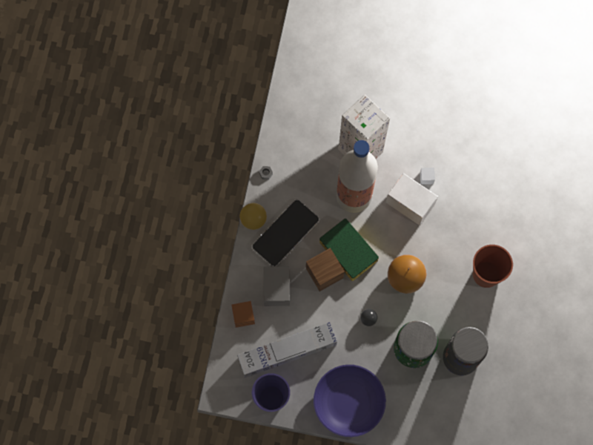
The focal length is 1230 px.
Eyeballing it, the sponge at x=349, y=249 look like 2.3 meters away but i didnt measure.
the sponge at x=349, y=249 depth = 2.57 meters.
